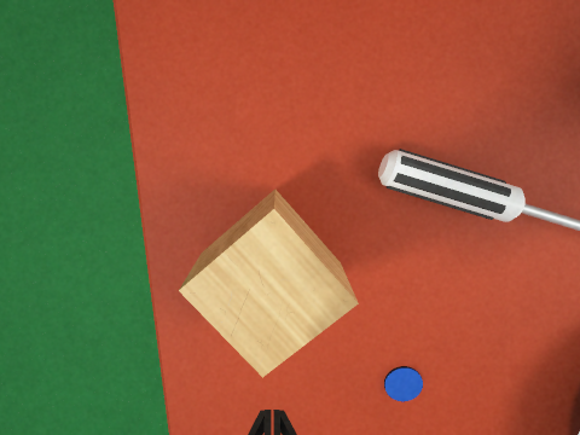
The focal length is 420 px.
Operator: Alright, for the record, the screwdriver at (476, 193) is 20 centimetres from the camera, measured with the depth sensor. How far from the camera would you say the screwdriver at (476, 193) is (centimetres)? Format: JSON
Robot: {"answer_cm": 20}
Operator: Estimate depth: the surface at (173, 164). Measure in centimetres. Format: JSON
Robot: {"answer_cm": 21.1}
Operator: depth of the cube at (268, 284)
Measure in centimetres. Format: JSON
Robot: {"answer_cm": 17.1}
